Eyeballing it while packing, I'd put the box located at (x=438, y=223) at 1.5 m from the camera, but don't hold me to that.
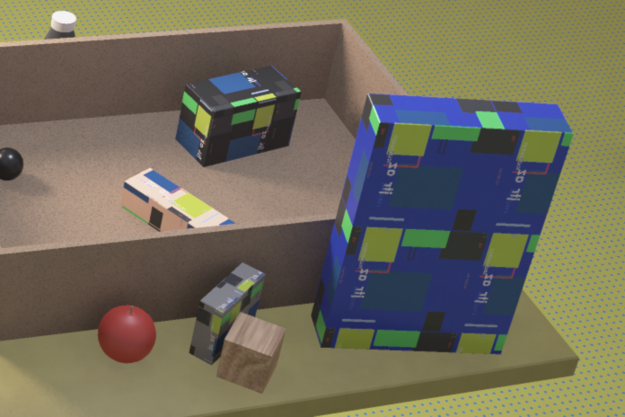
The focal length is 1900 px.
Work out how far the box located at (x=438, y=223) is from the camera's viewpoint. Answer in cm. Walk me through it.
True size: about 21.9 cm
Endpoints: (340, 200), (534, 250)
Apparent size = sqrt((534 - 340)^2 + (250 - 200)^2) = 200 px
Distance = focal length * true size / apparent size = 1900 * 21.9 / 200 = 208.1 cm
